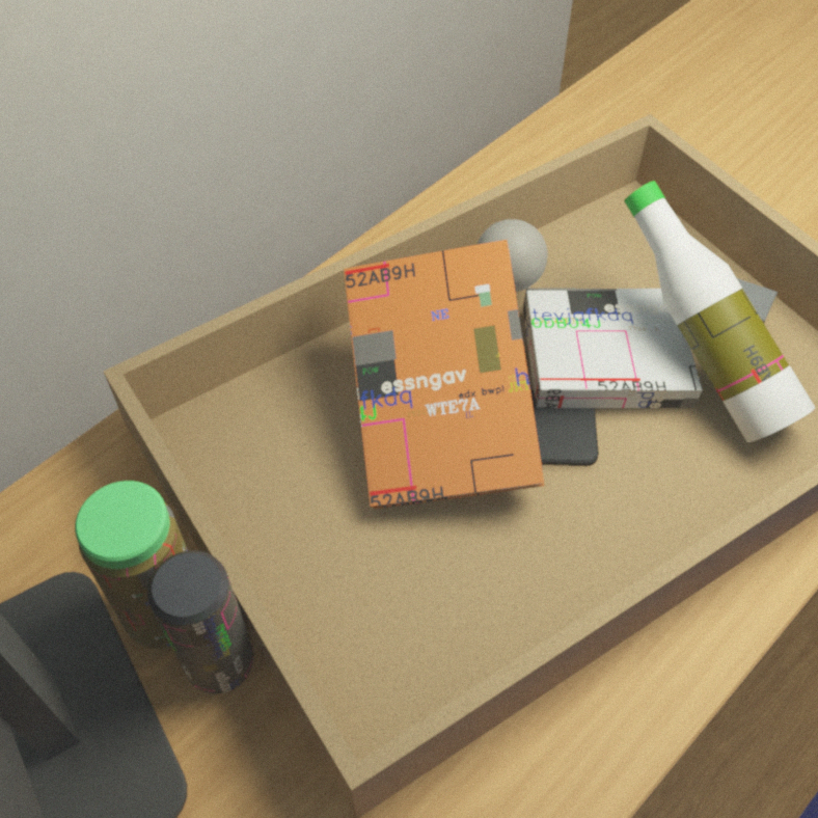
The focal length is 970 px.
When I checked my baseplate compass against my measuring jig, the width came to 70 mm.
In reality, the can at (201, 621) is 50 mm wide.
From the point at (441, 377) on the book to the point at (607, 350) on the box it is 166 mm.
